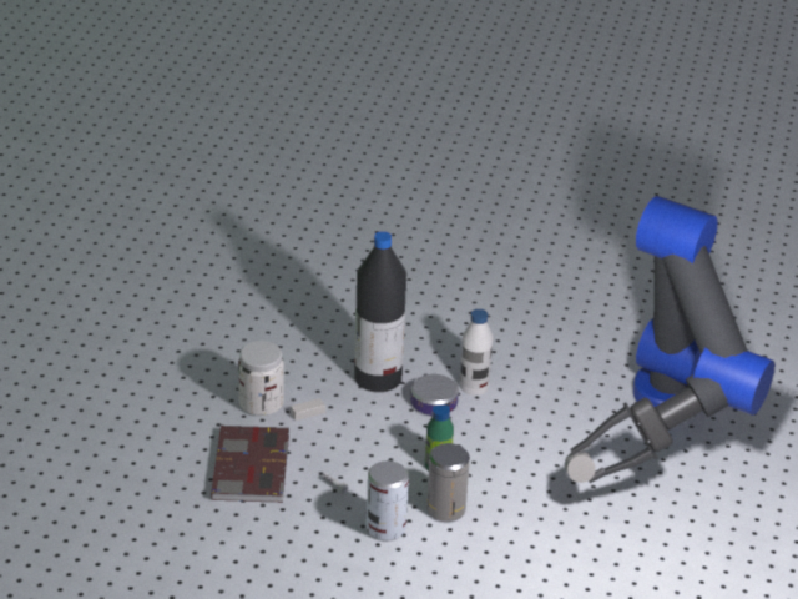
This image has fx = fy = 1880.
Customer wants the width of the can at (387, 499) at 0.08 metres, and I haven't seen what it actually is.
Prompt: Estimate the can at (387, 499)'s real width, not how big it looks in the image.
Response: 0.06 metres

